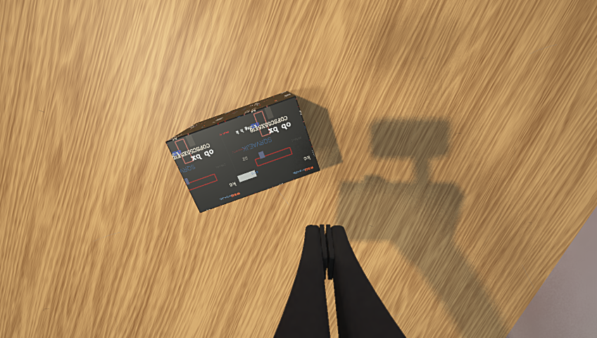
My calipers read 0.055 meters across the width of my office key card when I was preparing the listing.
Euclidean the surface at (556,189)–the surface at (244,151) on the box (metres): 0.354
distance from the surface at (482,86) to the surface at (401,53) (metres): 0.09
